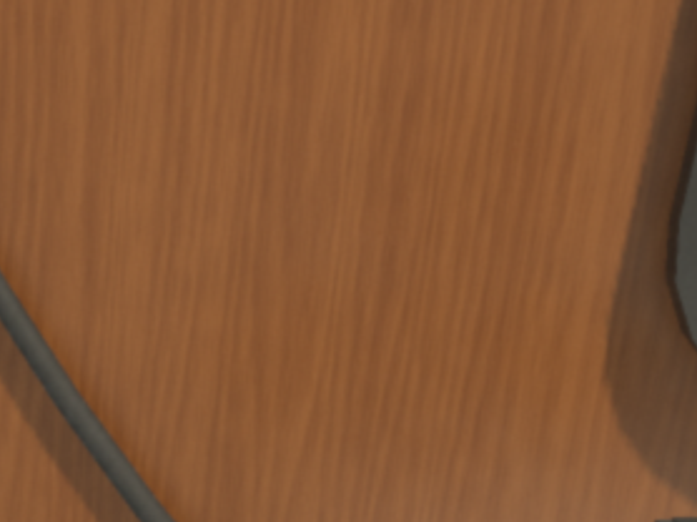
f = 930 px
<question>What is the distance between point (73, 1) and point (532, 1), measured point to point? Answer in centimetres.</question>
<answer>approx. 10 cm</answer>
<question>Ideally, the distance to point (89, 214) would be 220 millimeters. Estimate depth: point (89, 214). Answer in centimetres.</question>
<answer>approx. 21.6 cm</answer>
